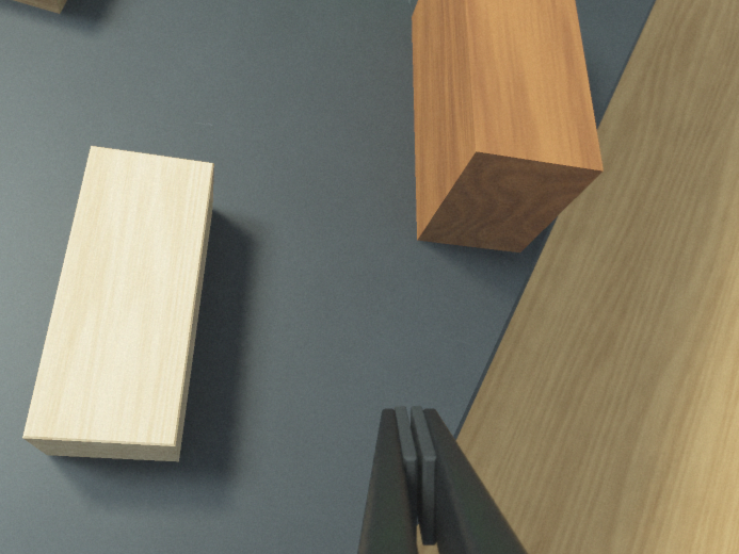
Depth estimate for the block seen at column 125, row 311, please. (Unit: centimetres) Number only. 18
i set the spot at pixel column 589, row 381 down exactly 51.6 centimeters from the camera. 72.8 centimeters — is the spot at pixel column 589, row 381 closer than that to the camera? Yes
